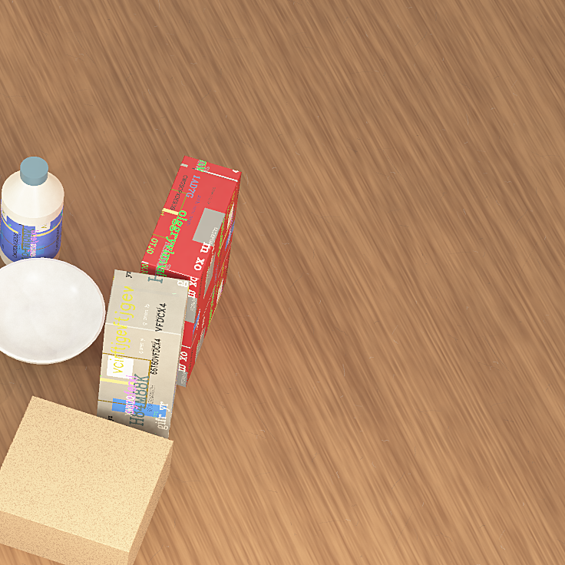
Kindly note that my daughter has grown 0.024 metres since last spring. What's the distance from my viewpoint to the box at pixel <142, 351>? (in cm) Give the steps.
True size ≈ 7.8 cm
Opposite edges: (103, 349), (178, 359)
Size in pixels = √((178 - 103)² + (359 - 349)²) = 76 px
Focal length ≈ 3050 px
Depth = focal length × true size / size in pixels = 3050 × 7.8 / 76 = 313.0 cm
